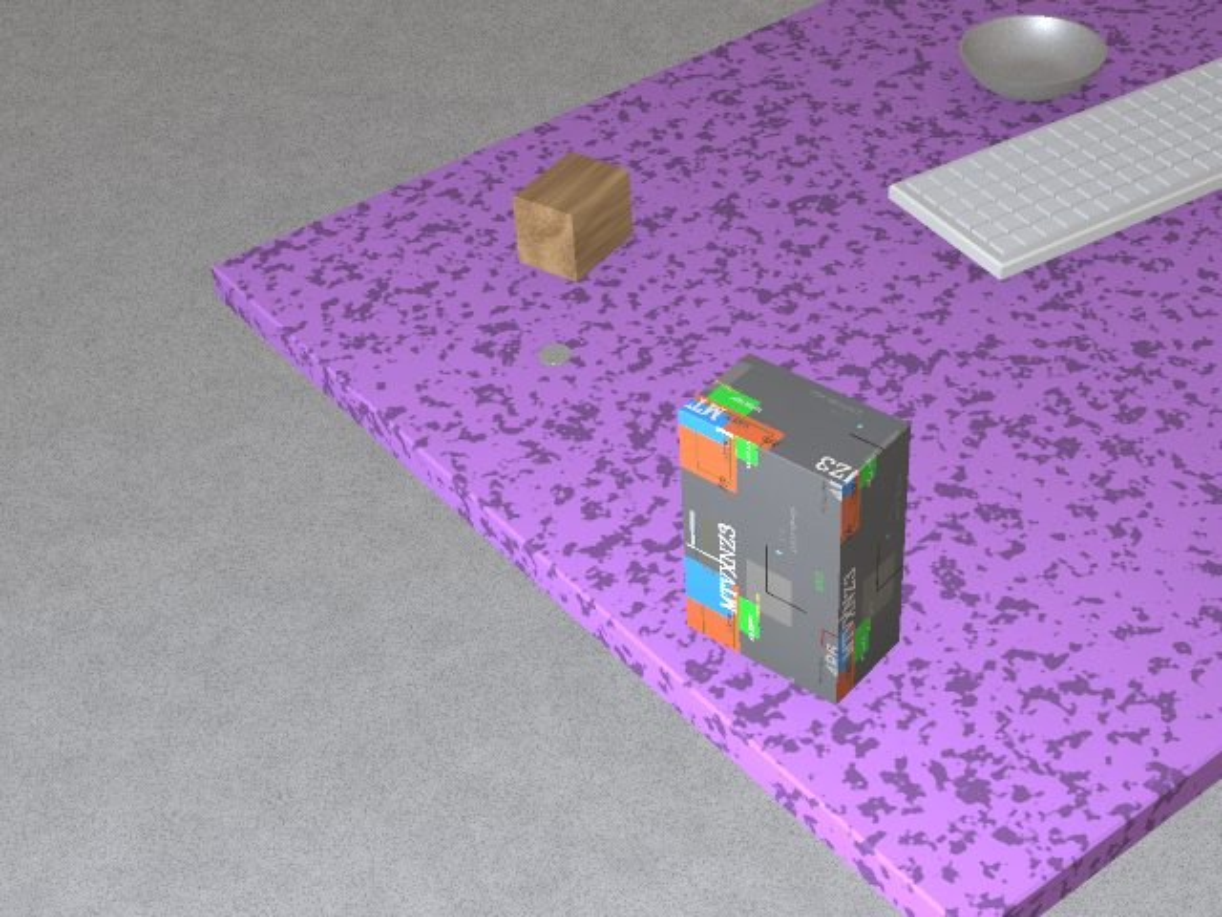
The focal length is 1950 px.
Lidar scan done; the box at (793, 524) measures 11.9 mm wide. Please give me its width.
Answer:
It looks closer to 11.9 centimetres, so I'd double-check that 11.9 mm.
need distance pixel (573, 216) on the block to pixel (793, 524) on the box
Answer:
I'd say 42.1 centimetres.
